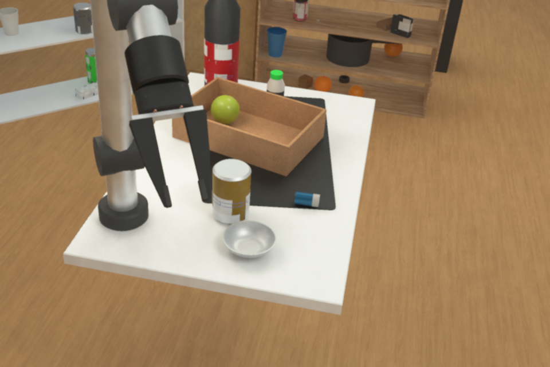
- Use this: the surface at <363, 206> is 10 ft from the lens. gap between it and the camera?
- 10 ft.
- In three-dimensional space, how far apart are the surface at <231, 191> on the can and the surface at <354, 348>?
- 3 ft.
